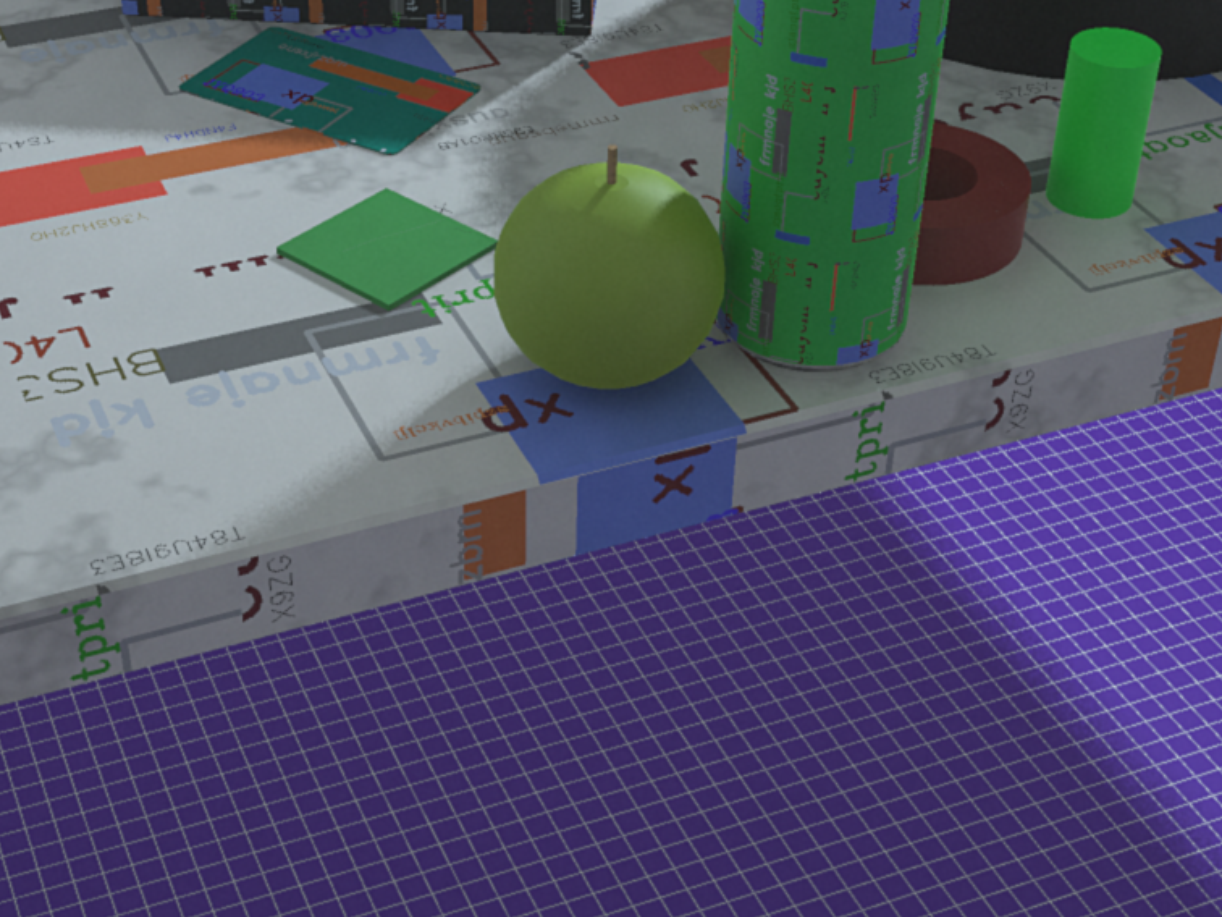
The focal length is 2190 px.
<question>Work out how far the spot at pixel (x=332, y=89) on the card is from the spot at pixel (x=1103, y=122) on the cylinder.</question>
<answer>24.6 cm</answer>
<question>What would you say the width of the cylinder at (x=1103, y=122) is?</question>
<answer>2.5 cm</answer>
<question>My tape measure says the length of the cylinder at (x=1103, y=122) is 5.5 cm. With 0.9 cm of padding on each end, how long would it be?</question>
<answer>7.3 cm</answer>
